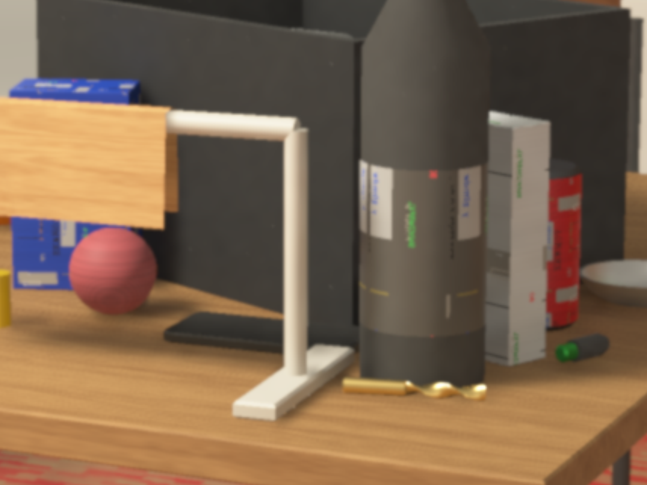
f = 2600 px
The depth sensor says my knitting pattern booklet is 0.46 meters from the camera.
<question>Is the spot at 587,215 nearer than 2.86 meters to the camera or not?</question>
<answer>yes</answer>
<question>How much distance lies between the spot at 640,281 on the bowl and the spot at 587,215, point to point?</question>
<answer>approx. 0.07 meters</answer>
